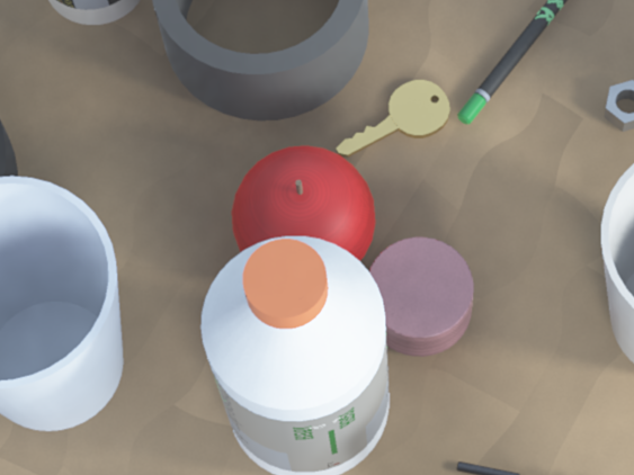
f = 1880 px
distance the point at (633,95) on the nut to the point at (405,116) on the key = 10.5 centimetres
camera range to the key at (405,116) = 85.9 centimetres
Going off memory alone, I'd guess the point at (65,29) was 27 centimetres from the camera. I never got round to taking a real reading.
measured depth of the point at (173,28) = 83.1 centimetres
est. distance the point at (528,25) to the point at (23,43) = 23.5 centimetres
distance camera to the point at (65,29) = 88.8 centimetres
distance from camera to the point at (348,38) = 83.4 centimetres
